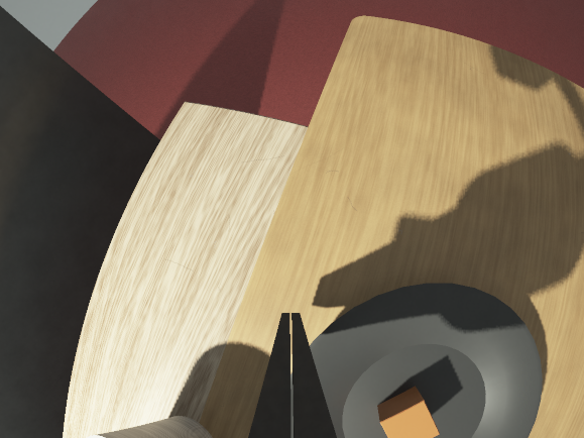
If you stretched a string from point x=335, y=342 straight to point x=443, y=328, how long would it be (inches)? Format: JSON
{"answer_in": 2.5}
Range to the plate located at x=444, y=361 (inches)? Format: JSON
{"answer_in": 5.3}
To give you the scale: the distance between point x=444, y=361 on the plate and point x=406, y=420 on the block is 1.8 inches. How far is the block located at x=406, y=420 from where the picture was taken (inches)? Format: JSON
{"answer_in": 4.4}
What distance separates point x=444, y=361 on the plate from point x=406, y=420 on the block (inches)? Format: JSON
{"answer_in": 1.8}
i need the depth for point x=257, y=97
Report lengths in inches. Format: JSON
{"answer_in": 40.4}
